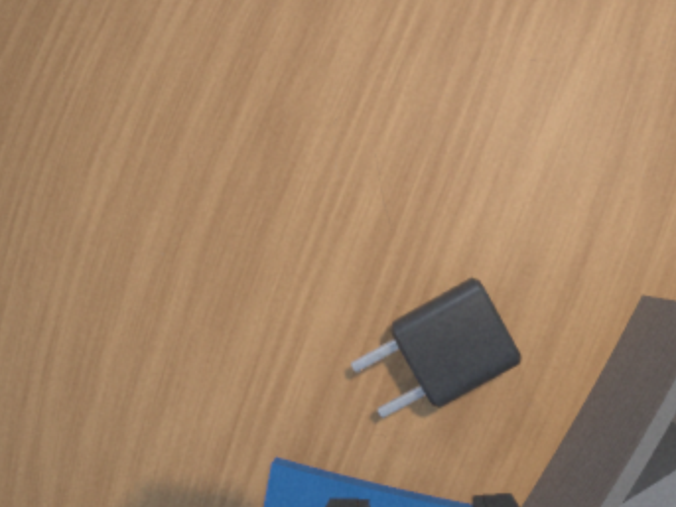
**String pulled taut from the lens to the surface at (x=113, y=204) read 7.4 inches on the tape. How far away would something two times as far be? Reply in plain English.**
That would be 14.8 inches.

